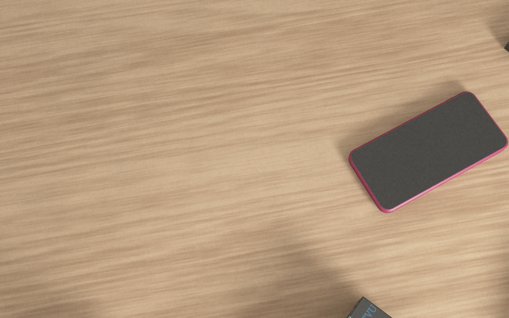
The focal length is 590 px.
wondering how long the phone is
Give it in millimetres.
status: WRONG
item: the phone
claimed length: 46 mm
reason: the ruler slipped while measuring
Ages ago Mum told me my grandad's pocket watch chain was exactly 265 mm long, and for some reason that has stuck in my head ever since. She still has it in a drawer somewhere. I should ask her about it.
143 mm

